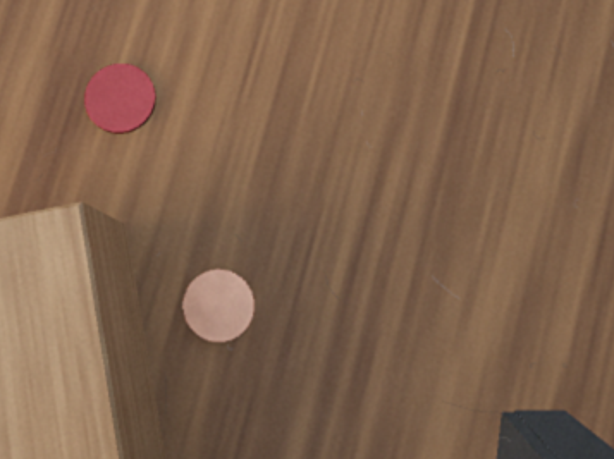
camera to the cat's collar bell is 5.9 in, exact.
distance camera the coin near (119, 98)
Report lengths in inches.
6.9 in
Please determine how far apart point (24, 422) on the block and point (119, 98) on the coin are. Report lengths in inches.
3.8 in
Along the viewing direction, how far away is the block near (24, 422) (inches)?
4.7 in
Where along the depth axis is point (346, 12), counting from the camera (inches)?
7.3 in
